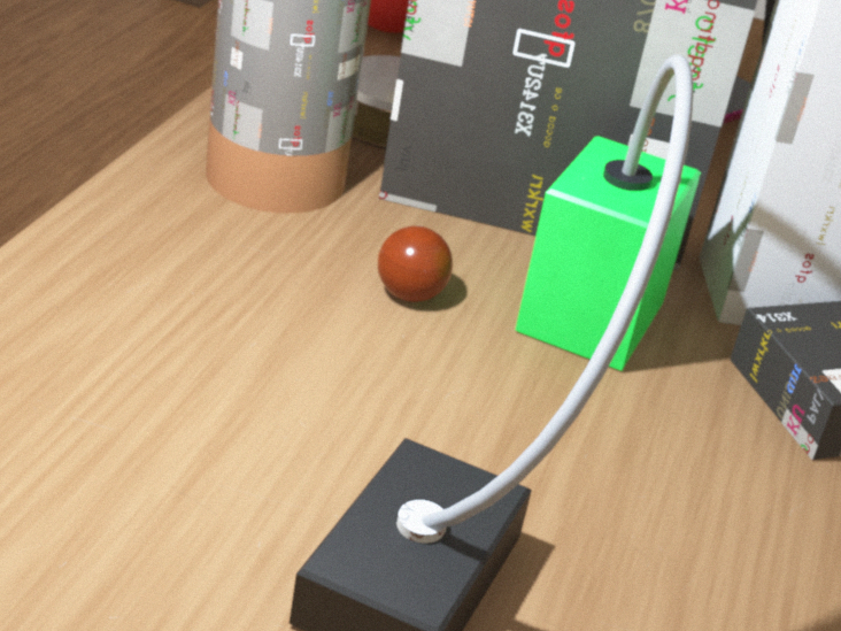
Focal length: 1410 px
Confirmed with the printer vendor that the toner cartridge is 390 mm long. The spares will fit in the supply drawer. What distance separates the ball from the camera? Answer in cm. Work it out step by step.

Real size ≈ 4.1 cm
Edges: (377, 263), (452, 263)
Apparent size = 452 − 377 = 75 px
Depth = focal length × real size / apparent size = 1410 × 4.1 / 75 = 77.1 cm
